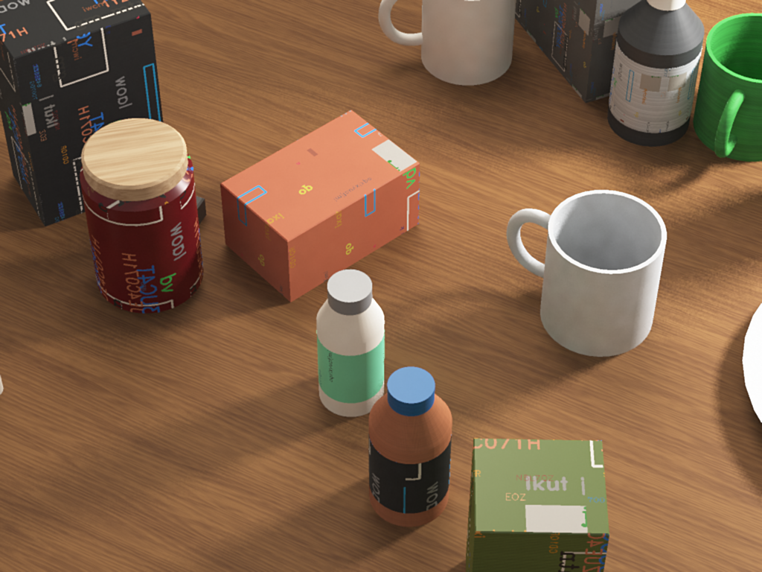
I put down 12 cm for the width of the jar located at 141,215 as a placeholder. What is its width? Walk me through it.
Depth ≈ 127.8 cm
Opposite edges: (87, 221), (196, 209)
Size in the image = √((196 - 87)² + (221 - 209)²) = 110 px
Focal length ≈ 1800 px
True size = depth · size in the image / focal length = 127.8 · 110 / 1800 = 7.8 cm
